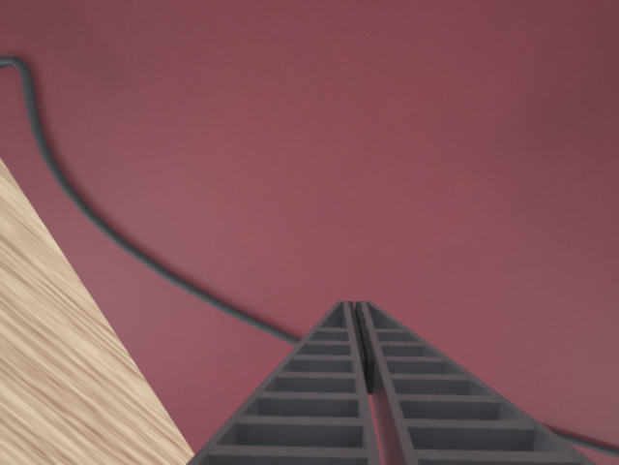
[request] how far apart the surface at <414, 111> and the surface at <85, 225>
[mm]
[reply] 157 millimeters.
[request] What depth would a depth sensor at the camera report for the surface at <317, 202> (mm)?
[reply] 158 millimeters.
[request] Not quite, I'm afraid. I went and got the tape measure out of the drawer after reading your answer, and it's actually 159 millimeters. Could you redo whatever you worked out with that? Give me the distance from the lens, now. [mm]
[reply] 159 millimeters.
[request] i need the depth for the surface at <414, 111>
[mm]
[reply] 147 millimeters.
